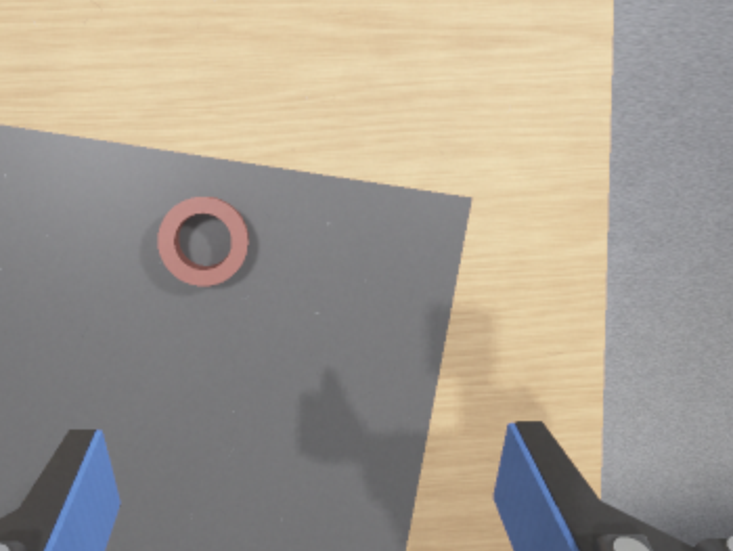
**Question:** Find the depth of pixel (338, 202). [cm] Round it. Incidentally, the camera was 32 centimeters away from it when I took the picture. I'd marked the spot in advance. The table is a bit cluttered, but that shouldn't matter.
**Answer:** 32 centimeters.

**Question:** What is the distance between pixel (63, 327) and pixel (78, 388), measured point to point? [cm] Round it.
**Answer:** 4 centimeters.

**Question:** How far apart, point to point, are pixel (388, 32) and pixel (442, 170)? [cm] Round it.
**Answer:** 9 centimeters.

